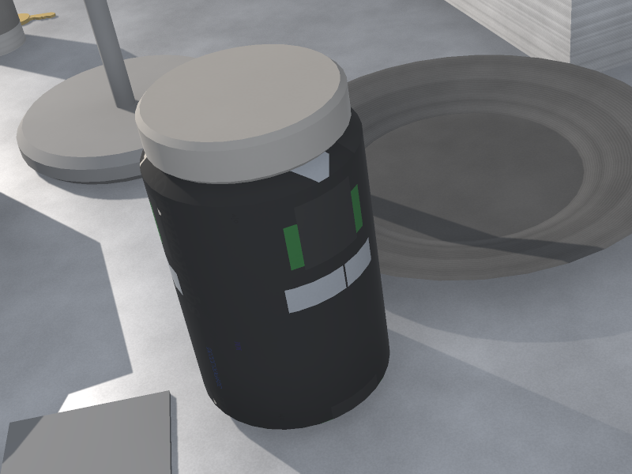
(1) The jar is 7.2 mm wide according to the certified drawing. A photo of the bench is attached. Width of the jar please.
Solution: About 7.2 cm, going by the photo. Is 7.2 mm a typo?
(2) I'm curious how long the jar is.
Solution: Roughly 13.9 cm at its longest.
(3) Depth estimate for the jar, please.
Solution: 28.4 cm, roughly.
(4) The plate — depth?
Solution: Looks like 46.3 cm.
